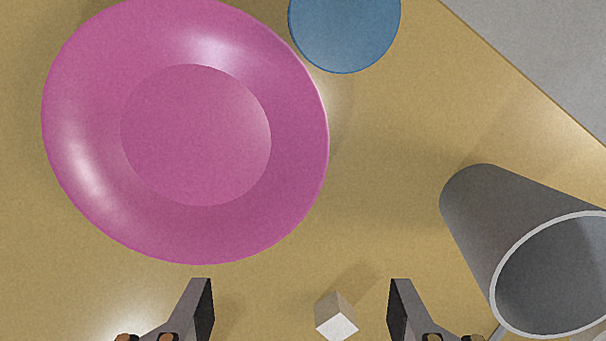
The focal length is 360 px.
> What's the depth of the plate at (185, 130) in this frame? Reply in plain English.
Maybe 24.9 centimetres.
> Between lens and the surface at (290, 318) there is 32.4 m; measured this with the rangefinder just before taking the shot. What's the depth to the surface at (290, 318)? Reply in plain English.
It looks closer to 32.4 centimetres, so I'd double-check that 32.4 m.
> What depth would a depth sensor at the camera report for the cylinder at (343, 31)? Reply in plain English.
Close to 19.5 centimetres.
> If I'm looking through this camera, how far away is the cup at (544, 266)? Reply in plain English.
That's 24.5 centimetres.
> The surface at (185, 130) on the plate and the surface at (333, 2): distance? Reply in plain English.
It comes to 13.1 centimetres.
